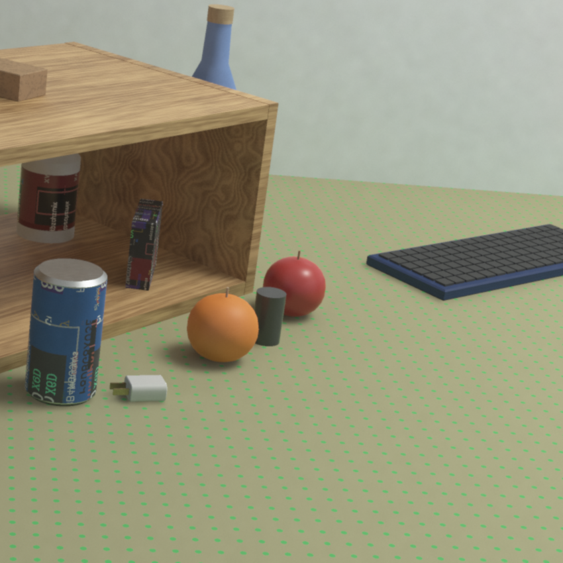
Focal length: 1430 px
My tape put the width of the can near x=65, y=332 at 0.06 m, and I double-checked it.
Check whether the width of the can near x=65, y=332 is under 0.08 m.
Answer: Yes
